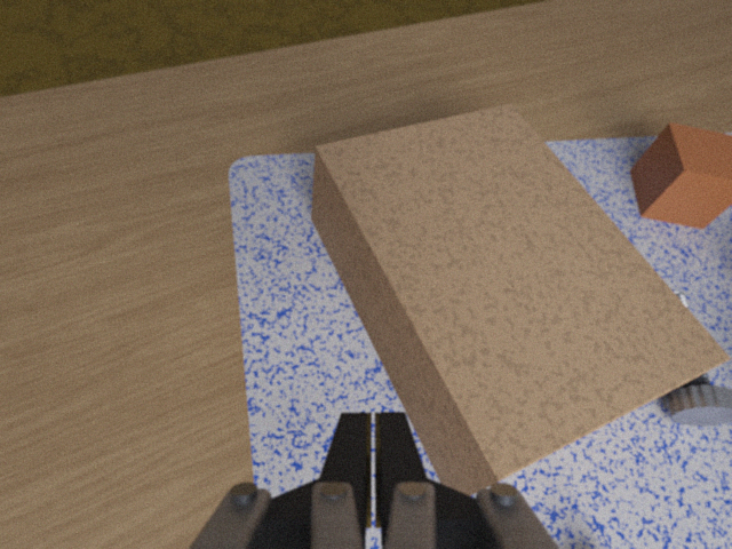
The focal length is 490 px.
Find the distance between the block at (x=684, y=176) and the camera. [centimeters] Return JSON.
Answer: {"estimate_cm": 28.8}
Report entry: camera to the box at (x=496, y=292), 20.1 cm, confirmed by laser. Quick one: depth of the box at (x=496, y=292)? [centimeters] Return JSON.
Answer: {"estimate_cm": 20.1}
